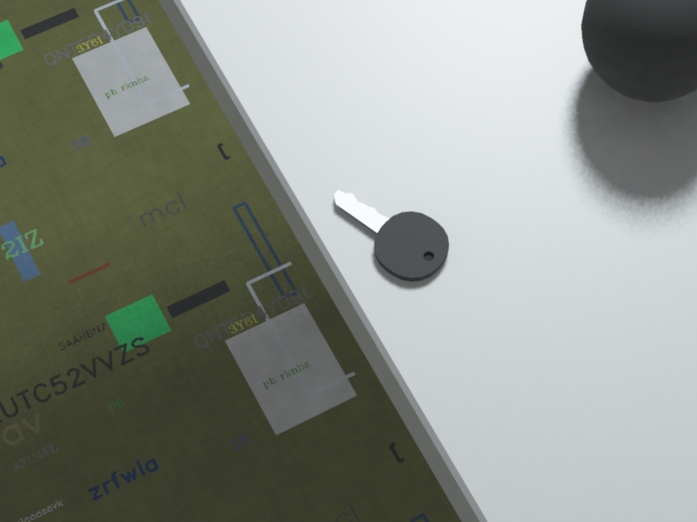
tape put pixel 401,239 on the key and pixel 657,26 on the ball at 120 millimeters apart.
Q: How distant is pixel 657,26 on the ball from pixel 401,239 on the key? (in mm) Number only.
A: 120
